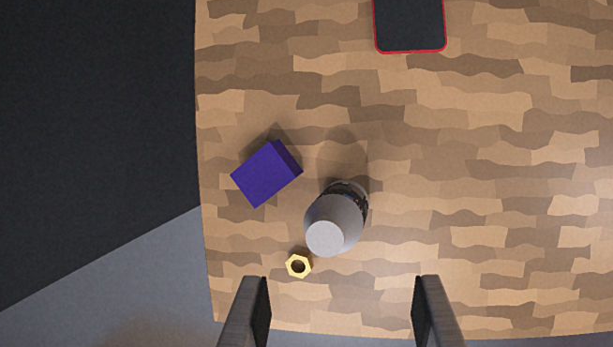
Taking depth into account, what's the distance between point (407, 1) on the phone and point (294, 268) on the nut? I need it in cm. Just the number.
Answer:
30.4
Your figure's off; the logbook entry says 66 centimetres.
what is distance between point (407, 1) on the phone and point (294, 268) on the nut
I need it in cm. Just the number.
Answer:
66
